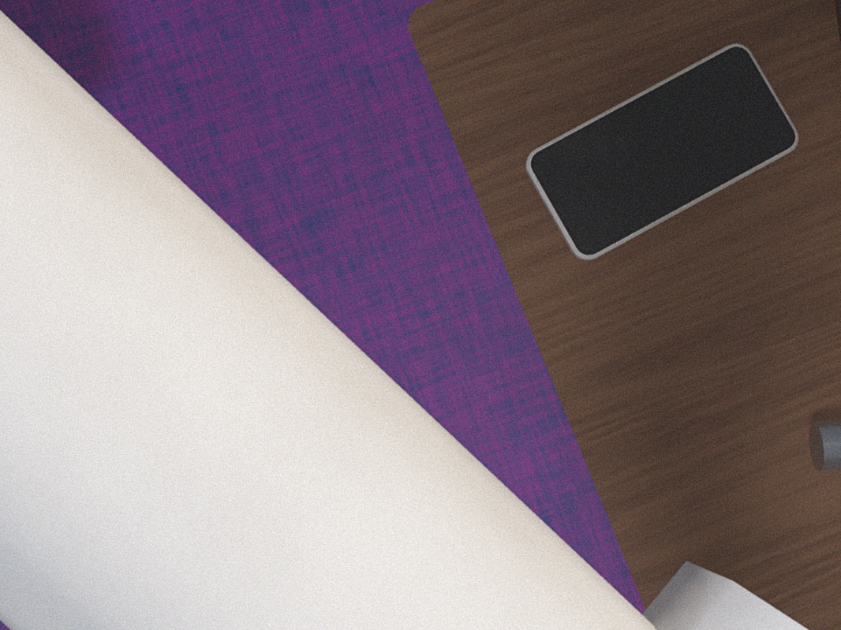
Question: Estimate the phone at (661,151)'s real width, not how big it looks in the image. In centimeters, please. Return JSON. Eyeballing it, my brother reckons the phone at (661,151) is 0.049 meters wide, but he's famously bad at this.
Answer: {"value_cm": 6.8}

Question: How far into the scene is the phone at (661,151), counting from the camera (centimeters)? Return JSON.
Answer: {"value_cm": 97.4}

